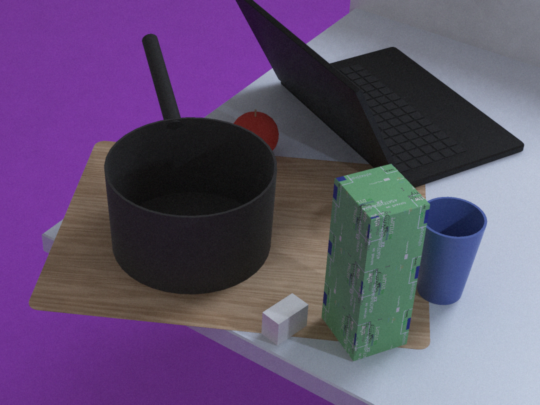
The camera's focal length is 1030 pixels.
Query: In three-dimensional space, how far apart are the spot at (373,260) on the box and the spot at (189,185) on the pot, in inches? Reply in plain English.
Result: Around 14.6 inches.
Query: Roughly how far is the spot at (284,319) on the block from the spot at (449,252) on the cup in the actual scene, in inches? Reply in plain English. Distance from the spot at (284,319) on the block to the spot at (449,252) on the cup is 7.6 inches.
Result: I get 7.6 inches.
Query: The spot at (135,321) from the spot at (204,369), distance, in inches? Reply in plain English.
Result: It comes to 7.5 inches.
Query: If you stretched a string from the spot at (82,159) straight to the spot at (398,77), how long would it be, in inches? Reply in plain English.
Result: It comes to 45.7 inches.
